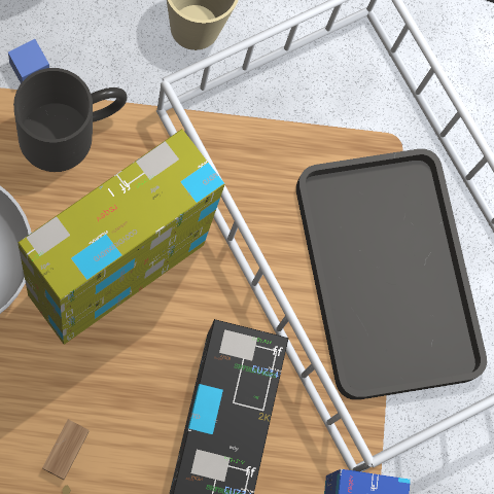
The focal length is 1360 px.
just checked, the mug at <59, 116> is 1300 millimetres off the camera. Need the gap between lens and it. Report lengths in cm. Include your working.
Depth = 130.0 cm (as stated)
Answer: 130.0 cm
